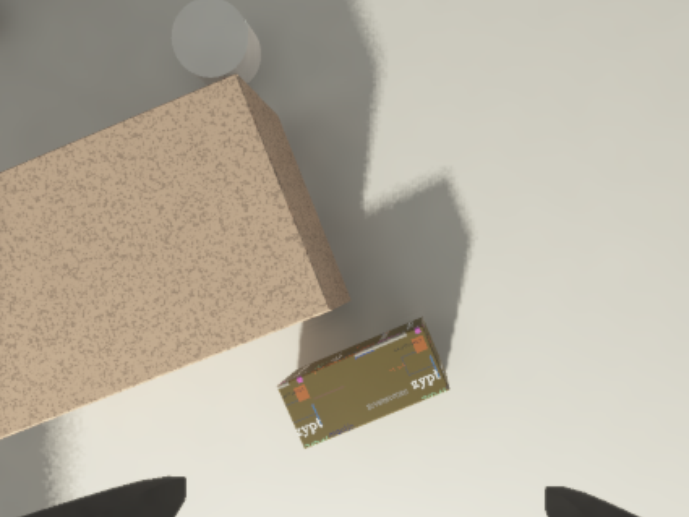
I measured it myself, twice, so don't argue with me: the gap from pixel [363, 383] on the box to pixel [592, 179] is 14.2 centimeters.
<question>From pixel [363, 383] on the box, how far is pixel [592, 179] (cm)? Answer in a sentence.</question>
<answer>It comes to 14.2 cm.</answer>
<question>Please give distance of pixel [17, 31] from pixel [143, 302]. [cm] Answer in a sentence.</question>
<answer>I get 16.2 cm.</answer>
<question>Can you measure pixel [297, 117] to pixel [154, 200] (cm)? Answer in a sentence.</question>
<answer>It comes to 8.2 cm.</answer>
